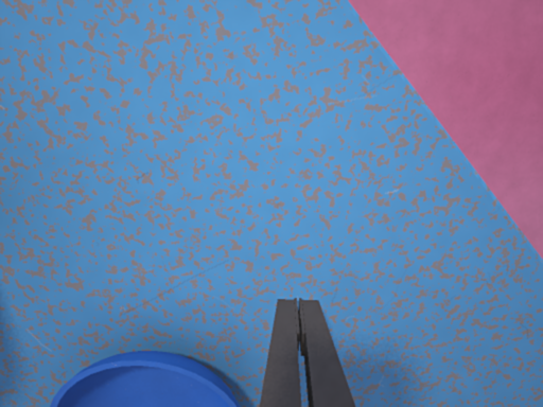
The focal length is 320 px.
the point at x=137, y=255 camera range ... 153 millimetres
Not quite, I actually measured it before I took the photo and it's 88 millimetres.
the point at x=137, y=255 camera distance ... 88 millimetres
